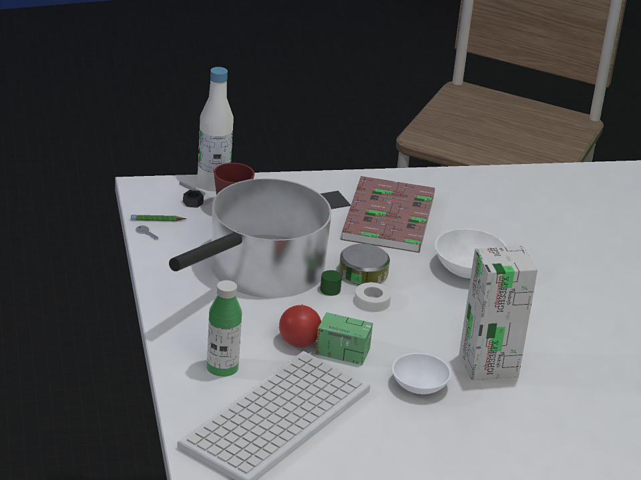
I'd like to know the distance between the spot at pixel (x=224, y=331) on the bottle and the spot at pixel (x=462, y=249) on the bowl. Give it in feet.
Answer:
approximately 1.9 ft
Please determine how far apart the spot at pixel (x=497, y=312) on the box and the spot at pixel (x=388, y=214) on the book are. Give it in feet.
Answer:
approximately 1.6 ft
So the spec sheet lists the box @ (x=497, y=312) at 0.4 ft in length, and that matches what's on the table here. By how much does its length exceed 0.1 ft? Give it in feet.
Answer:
0.3 ft
